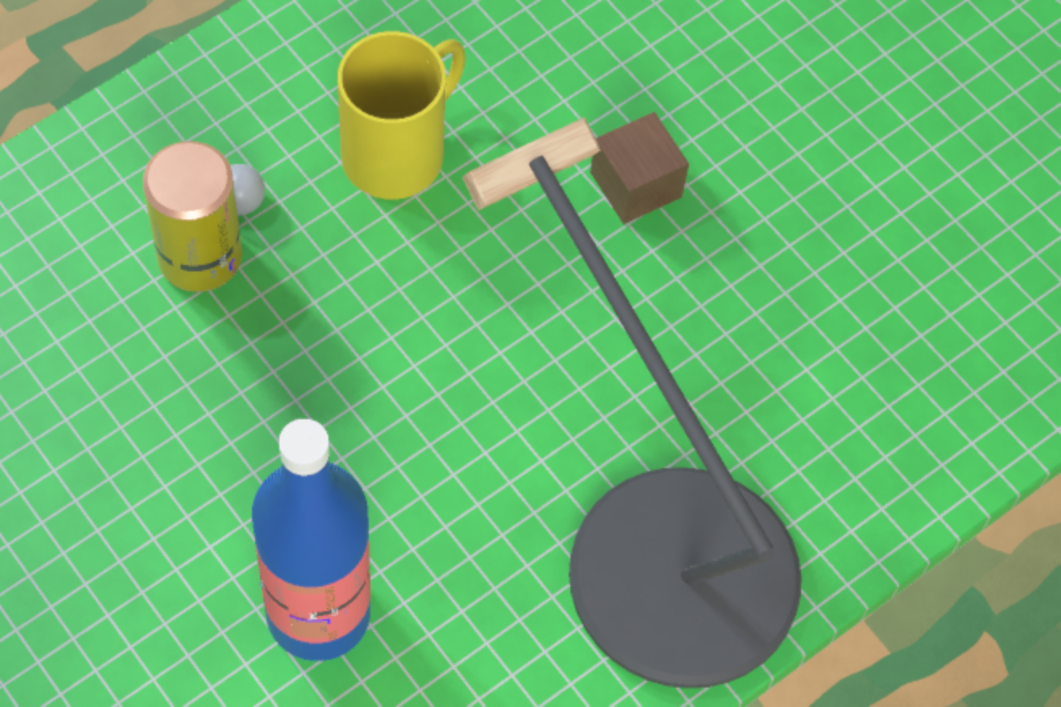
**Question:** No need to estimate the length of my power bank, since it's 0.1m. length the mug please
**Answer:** 0.13m

